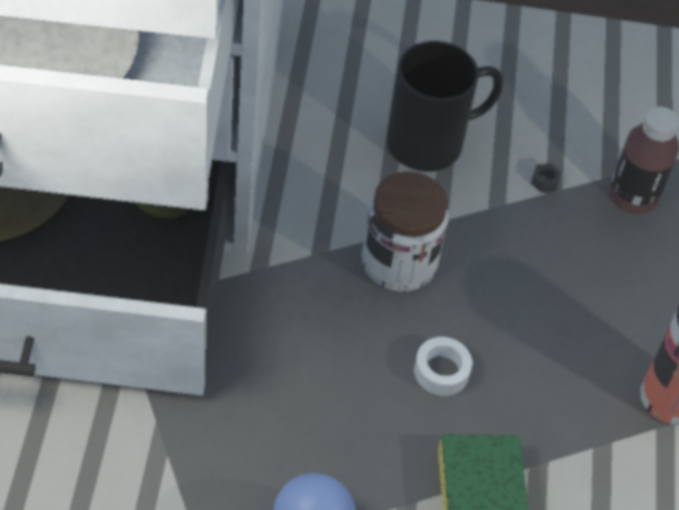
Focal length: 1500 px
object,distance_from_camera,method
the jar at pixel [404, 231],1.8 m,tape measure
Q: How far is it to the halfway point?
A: 0.9 m.
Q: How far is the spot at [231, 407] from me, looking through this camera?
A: ~1.79 m.
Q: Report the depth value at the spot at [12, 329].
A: ~1.69 m.
